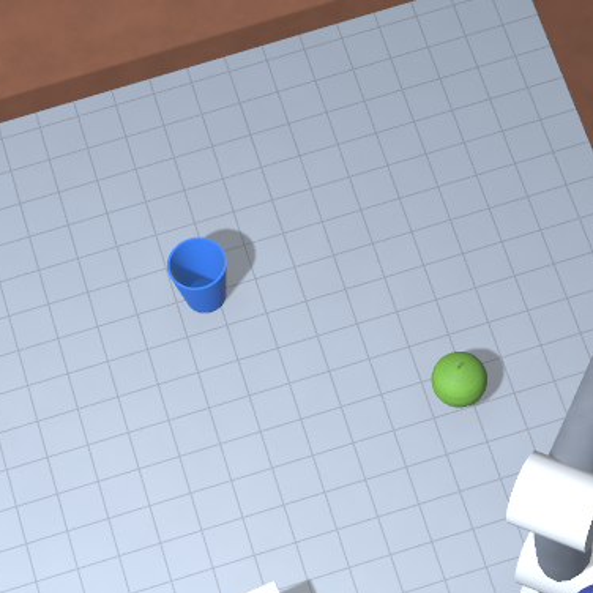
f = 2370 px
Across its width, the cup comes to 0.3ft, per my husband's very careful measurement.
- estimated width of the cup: 0.3ft
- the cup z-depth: 12ft
